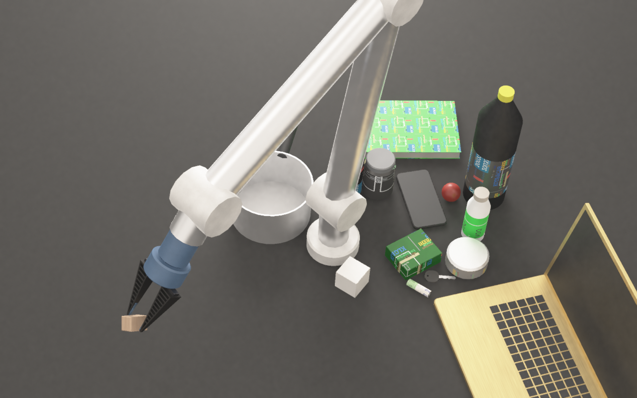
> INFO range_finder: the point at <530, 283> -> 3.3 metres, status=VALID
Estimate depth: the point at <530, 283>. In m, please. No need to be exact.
3.3 metres.
